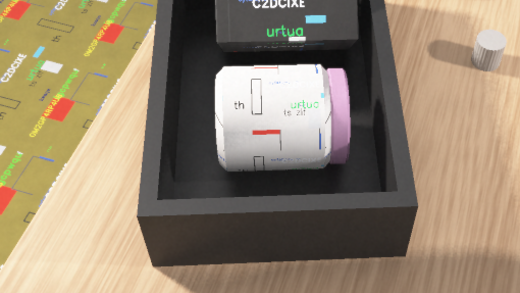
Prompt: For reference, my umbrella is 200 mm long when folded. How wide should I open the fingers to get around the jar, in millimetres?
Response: Around 103 mm.

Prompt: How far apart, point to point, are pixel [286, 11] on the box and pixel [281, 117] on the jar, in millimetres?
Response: Around 117 mm.

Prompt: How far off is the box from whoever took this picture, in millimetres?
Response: Around 646 mm.

